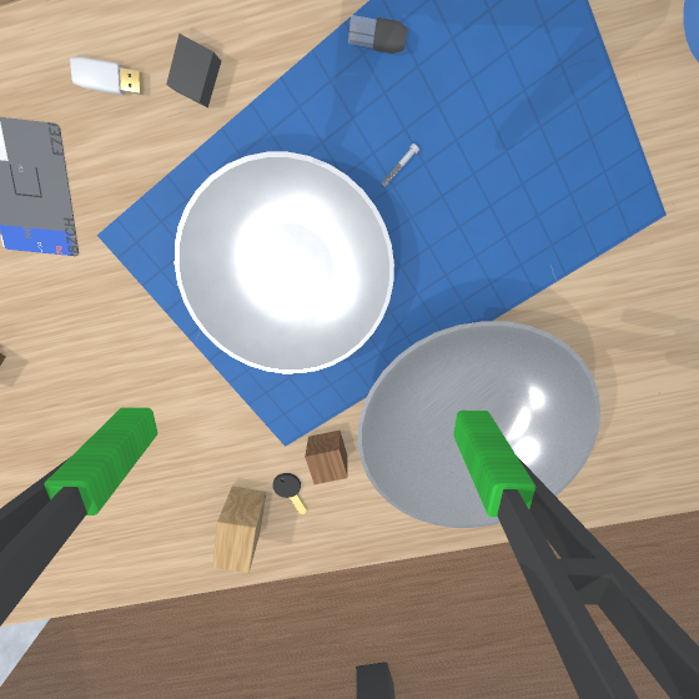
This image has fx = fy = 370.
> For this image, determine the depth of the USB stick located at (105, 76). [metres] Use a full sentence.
The camera sees the USB stick located at (105, 76) at a depth of 0.23 m.
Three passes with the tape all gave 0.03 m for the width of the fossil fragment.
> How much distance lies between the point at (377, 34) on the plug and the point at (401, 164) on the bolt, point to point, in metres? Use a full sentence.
A string stretched from the point at (377, 34) on the plug to the point at (401, 164) on the bolt would measure 0.07 m.
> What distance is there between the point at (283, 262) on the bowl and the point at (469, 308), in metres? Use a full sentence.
The point at (283, 262) on the bowl and the point at (469, 308) are 0.15 m apart.
